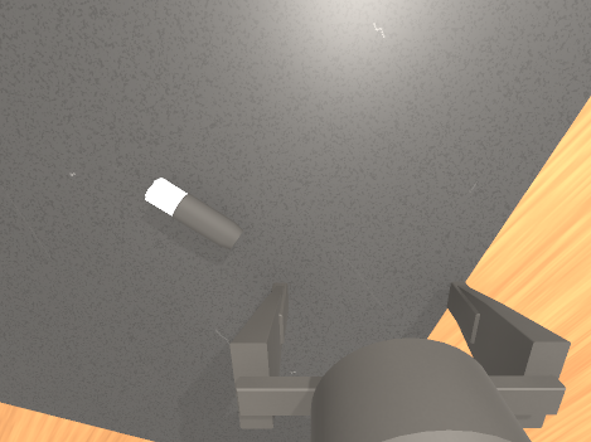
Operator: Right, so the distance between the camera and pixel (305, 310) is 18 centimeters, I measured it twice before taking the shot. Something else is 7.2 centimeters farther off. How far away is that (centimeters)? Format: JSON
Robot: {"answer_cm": 25.2}
